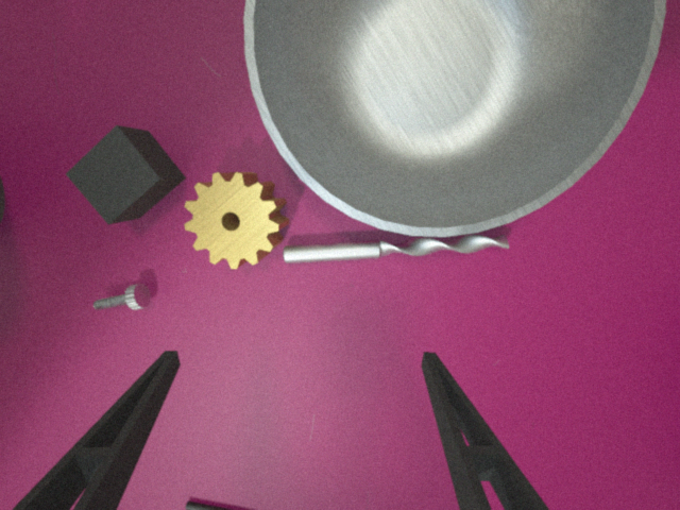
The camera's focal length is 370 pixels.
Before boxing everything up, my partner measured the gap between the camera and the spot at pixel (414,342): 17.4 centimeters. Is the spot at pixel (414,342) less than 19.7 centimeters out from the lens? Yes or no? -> Yes.
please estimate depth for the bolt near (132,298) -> 16.9 centimeters.
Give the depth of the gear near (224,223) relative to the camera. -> 15.2 centimeters.
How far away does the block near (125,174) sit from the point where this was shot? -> 14.7 centimeters.
